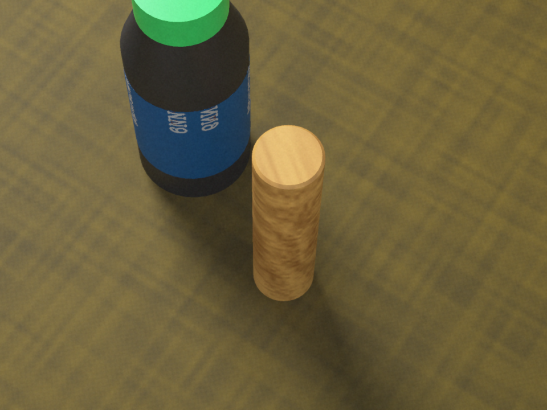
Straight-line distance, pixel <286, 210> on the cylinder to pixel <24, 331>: 12 centimetres.
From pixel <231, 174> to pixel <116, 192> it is 4 centimetres.
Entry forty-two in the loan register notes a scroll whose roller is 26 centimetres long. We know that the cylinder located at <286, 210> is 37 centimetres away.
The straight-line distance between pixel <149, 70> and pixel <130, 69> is 1 centimetre.
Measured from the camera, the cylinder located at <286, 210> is 37 centimetres away.
